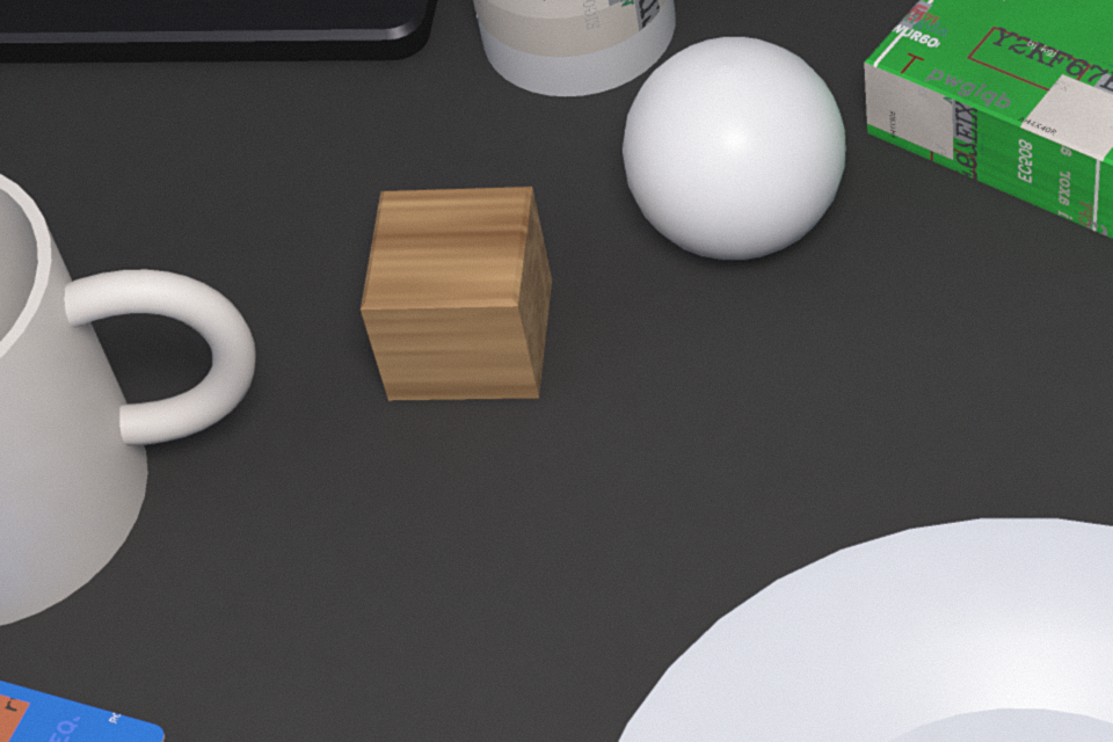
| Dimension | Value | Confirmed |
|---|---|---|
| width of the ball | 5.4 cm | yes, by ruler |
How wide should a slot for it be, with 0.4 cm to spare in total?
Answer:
5.8 cm
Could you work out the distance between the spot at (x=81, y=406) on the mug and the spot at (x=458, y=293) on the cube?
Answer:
About 9.1 cm
